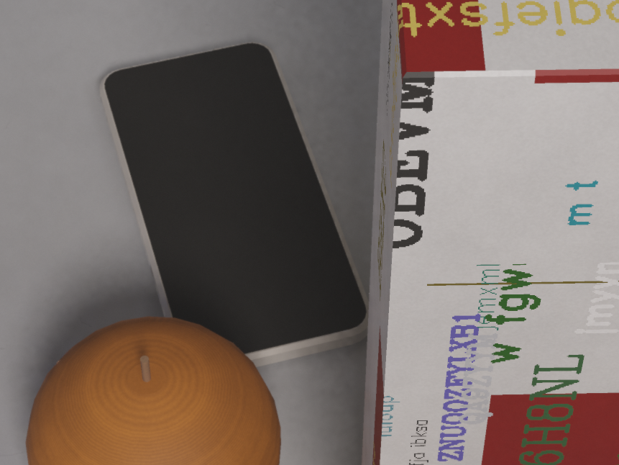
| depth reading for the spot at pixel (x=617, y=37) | 372 millimeters |
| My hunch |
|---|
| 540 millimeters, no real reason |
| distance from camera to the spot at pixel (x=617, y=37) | 372 millimeters |
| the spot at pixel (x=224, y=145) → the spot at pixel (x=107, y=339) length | 144 millimeters |
